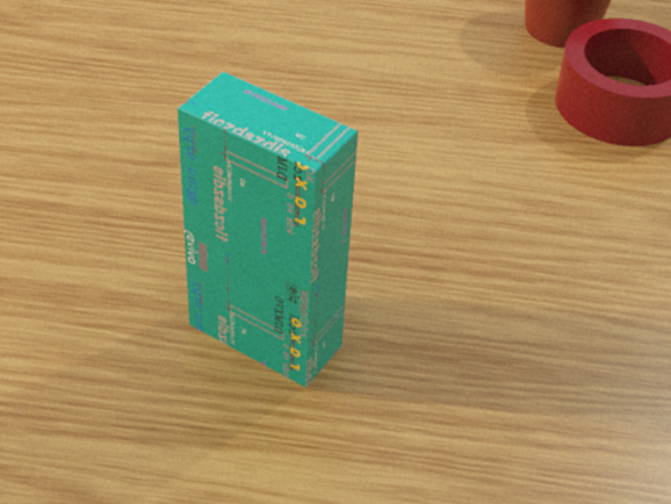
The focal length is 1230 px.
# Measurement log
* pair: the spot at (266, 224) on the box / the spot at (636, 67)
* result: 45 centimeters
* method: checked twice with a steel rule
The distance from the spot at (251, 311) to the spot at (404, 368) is 10.9 centimeters.
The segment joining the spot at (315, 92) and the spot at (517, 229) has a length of 21.3 centimeters.
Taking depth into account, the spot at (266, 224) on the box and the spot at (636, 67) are 45 centimeters apart.
